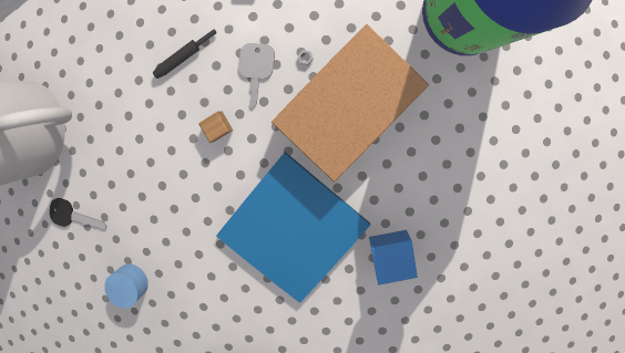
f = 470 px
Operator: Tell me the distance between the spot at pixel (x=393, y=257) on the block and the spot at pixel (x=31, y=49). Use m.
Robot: 0.34 m.
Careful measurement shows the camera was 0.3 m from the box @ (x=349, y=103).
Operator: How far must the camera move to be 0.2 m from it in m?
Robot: 0.1 m.
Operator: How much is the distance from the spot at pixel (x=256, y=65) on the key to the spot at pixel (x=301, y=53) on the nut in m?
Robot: 0.034 m.
